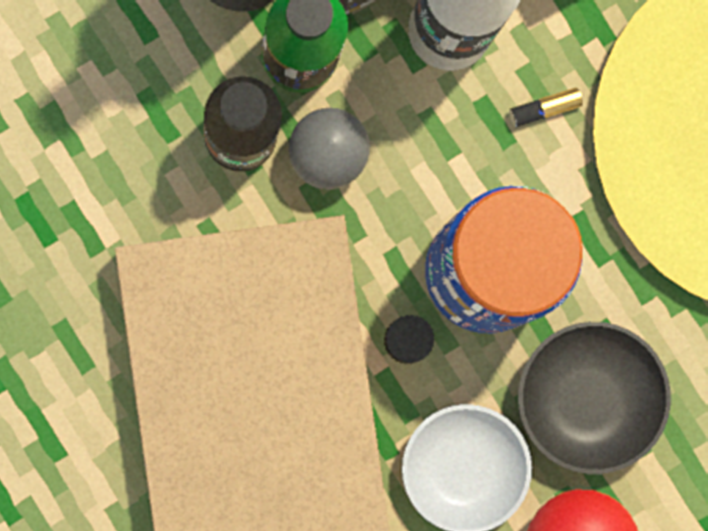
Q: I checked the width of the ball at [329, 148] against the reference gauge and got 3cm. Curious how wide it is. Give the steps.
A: True span ≈ 3.0 cm, as given
No estimate is needed, so the answer is 3.0 cm.
